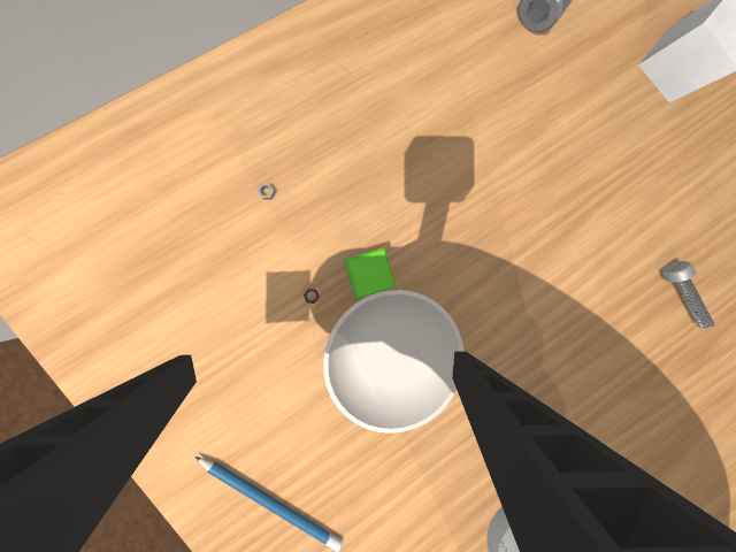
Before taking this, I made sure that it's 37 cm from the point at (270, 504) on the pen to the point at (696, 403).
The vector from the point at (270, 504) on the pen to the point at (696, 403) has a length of 37 cm.
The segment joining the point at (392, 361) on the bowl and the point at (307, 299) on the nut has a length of 7.7 cm.
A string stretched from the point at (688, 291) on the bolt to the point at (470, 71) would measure 25.2 cm.
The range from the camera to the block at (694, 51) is 21.5 cm.
